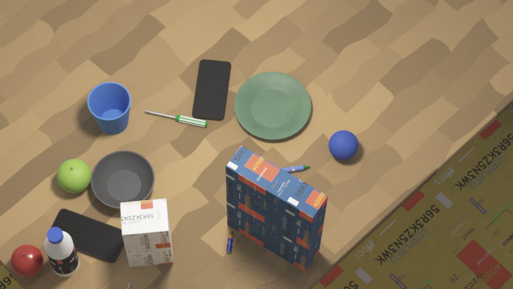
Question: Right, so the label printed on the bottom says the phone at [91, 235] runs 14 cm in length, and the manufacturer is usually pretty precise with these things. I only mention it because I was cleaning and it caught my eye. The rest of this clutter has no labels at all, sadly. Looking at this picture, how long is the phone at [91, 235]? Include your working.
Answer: Real size = 14.0 cm (from the question)
So the length is 14.0 cm.
